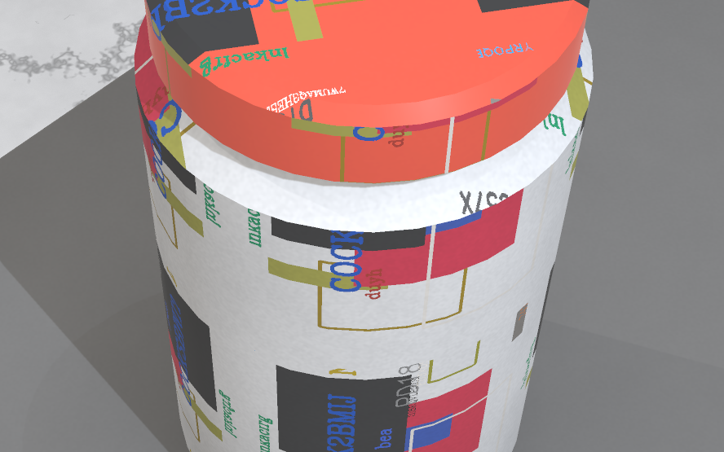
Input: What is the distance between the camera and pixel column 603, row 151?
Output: Around 346mm
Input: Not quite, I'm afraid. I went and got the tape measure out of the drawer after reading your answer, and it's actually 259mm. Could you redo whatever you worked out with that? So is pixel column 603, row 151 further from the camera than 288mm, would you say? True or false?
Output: False
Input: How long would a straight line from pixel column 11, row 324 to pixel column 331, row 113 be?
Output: Around 109mm
